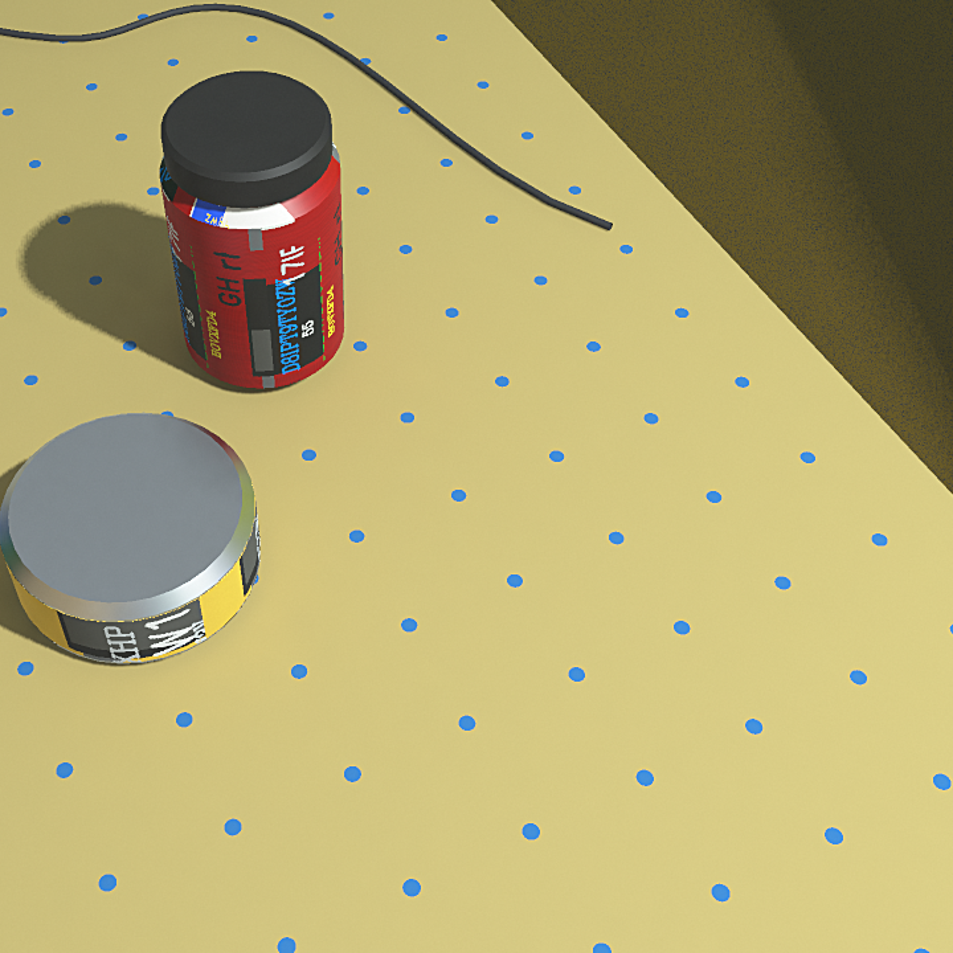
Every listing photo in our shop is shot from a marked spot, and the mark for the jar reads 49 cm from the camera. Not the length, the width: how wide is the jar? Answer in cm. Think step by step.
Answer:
Depth ≈ 49.0 cm (given)
Edges: (168, 231), (340, 227)
Span in pixels = √((340 - 168)² + (231 - 227)²) = 172 px
Focal length ≈ 1400 px
Real span = depth × span in pixels / focal length = 49.0 × 172 / 1400 = 6.0 cm
